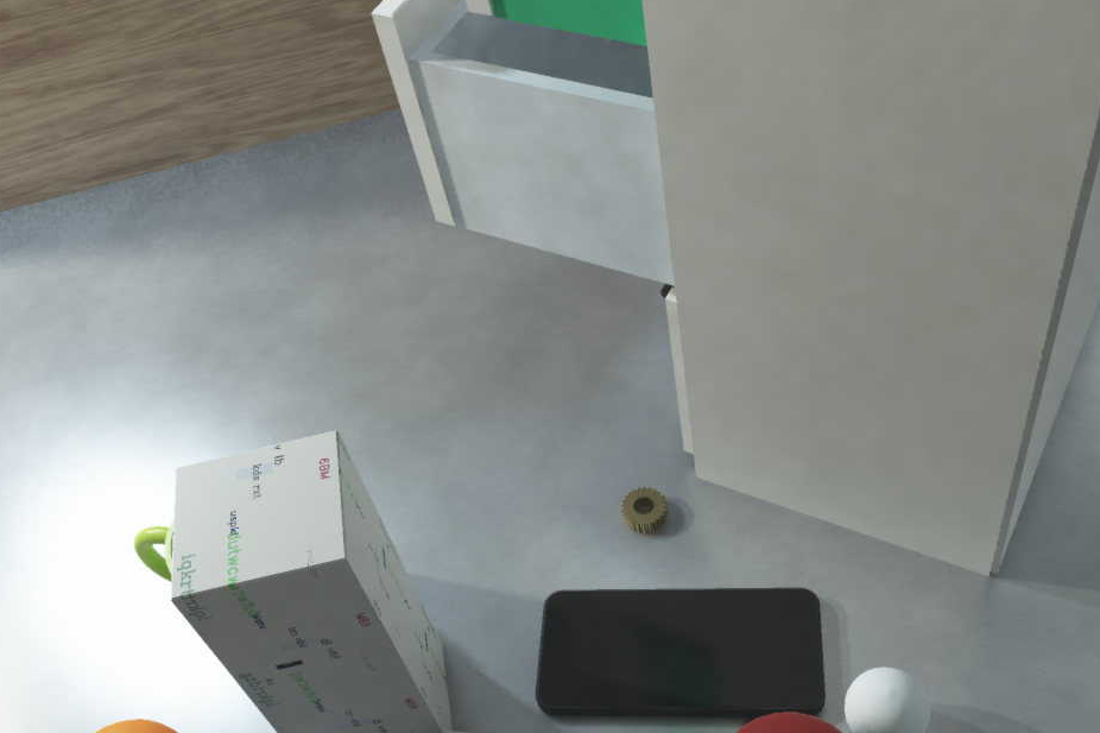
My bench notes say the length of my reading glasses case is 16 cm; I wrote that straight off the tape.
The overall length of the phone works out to 15 cm.
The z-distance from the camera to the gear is 70 cm.
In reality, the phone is 7 cm wide.
